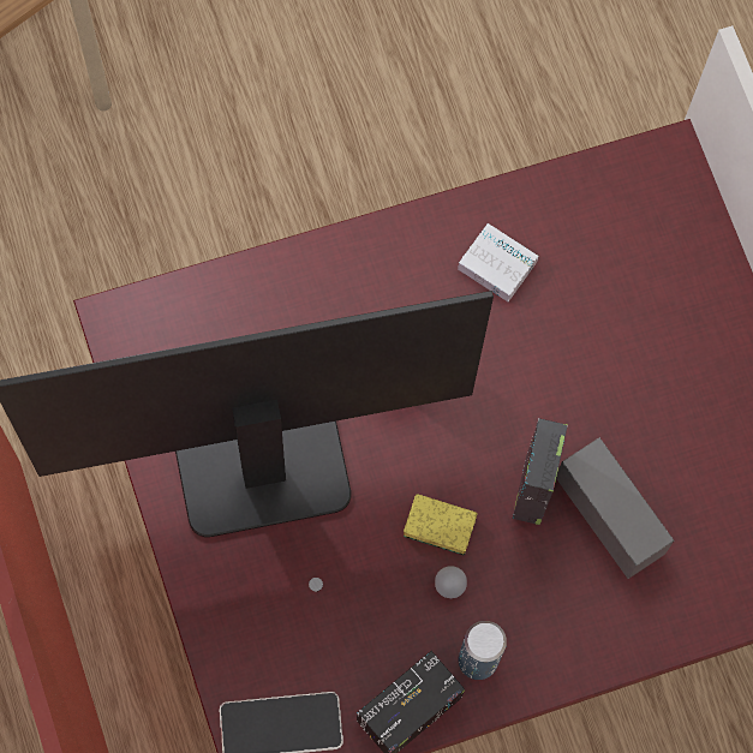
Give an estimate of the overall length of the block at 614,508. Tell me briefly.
close to 0.18 meters
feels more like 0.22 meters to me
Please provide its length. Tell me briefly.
Maybe 0.18 meters.
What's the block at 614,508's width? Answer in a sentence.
It measures about 0.08 meters.
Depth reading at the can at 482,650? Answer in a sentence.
I'd estimate 2.43 meters.
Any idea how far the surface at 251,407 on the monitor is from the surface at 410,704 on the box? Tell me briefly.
About 0.44 meters, straight-line.
